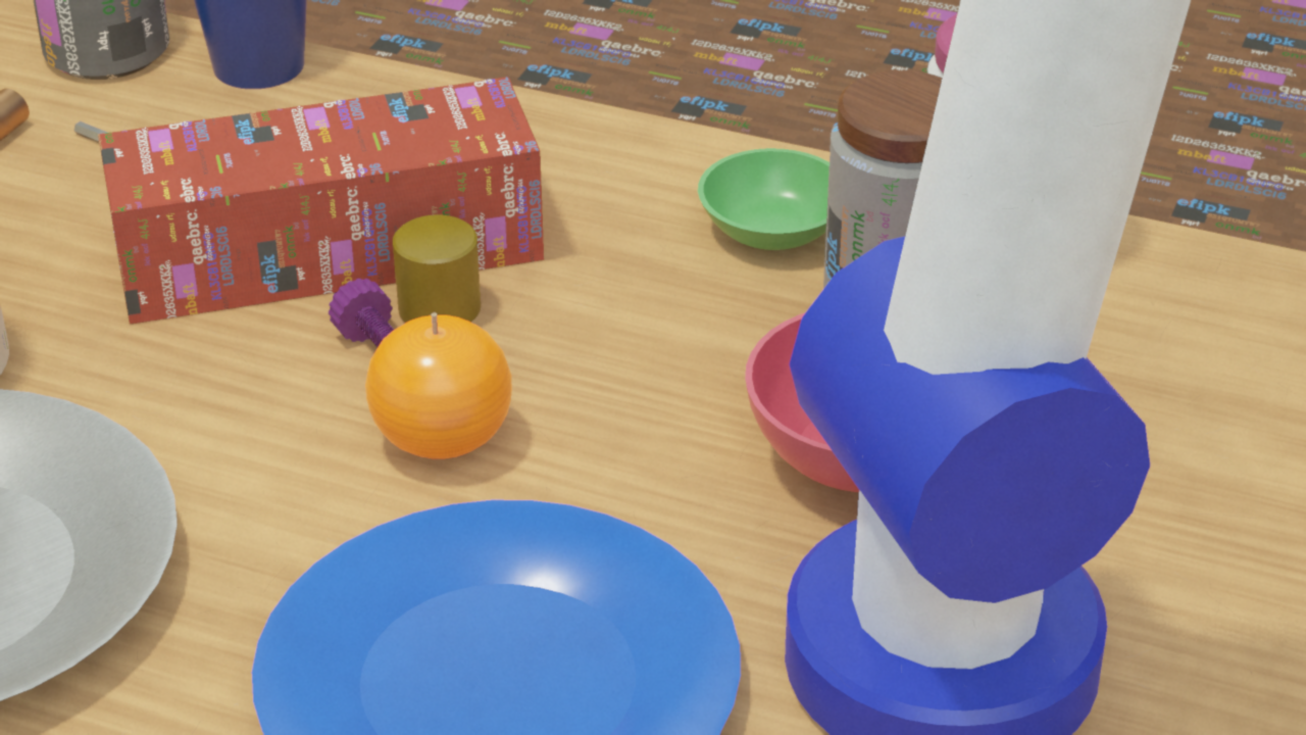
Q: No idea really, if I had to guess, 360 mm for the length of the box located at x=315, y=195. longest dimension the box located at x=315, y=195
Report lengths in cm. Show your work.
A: Distance from the camera ≈ 118.8 cm
Edge pixels: (113, 229), (540, 163)
Span in pixels = sqrt((540 - 113)^2 + (229 - 163)^2) = 432 px
Focal length ≈ 2480 px
Physical span = distance from the camera * span in pixels / focal length = 118.8 * 432 / 2480 = 20.7 cm
